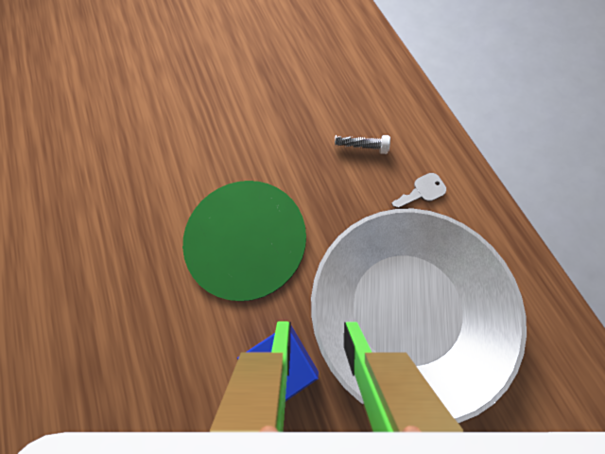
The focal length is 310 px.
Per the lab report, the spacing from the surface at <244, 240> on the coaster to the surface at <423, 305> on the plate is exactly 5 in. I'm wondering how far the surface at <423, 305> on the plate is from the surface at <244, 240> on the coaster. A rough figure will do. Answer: 5 in
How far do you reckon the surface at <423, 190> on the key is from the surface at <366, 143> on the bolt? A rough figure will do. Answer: 2 in
